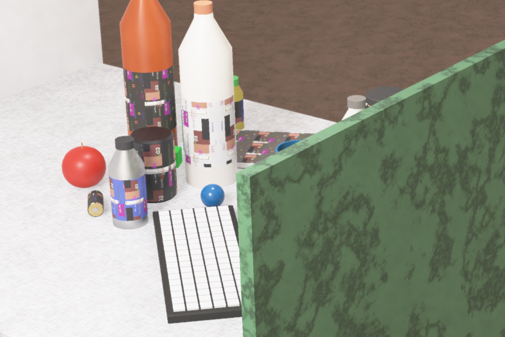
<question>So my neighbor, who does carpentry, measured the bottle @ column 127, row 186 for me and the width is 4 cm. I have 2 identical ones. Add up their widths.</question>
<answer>It works out to 8 cm.</answer>
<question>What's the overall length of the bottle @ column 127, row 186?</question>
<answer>It's 11 cm long.</answer>
